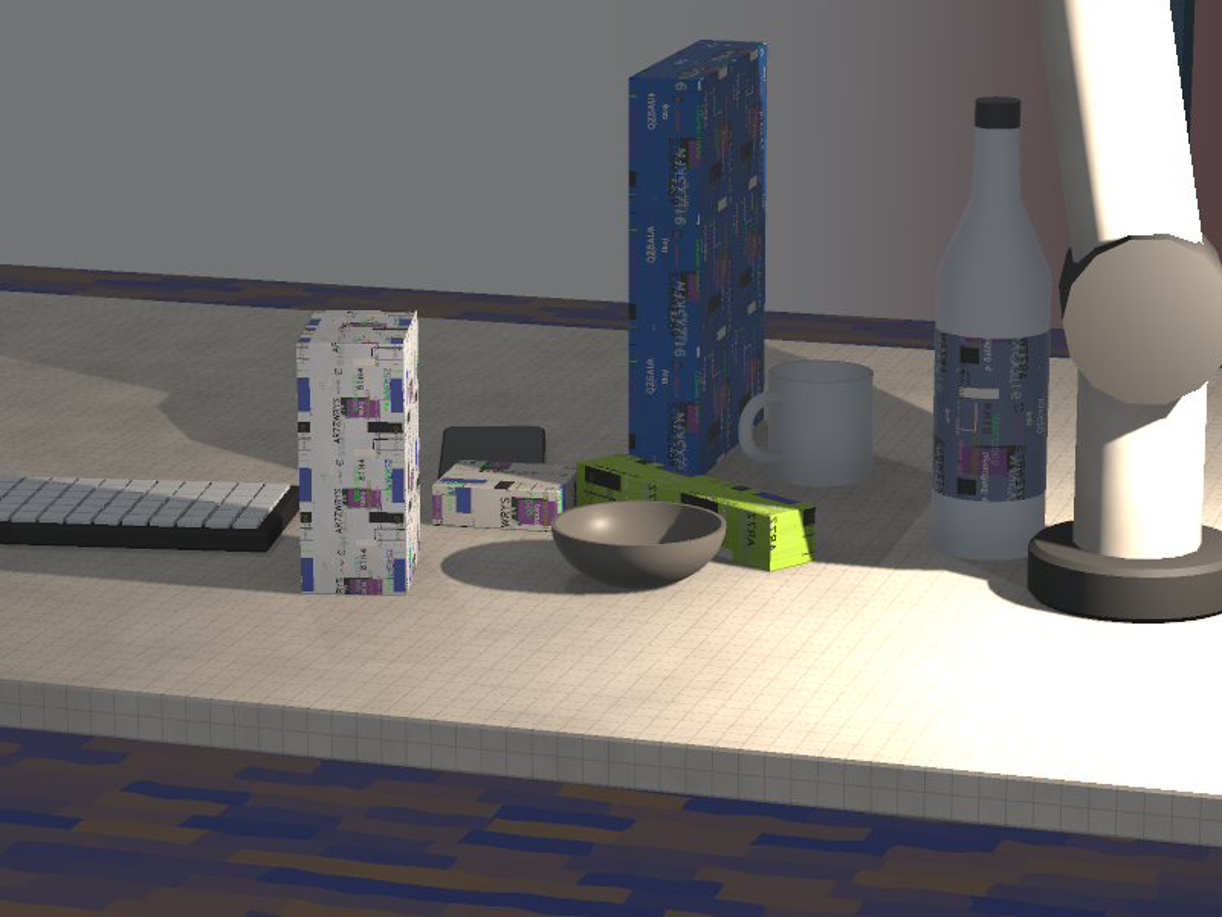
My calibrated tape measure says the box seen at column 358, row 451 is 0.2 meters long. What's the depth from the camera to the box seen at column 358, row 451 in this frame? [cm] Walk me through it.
True size ≈ 20.0 cm, as given
Edge pixels: (356, 310), (360, 593)
Apparent size = √((360 - 356)² + (593 - 310)²) = 283 px
Focal length ≈ 3800 px
Distance from the camera = focal length × true size / apparent size = 3800 × 20.0 / 283 = 268.6 cm
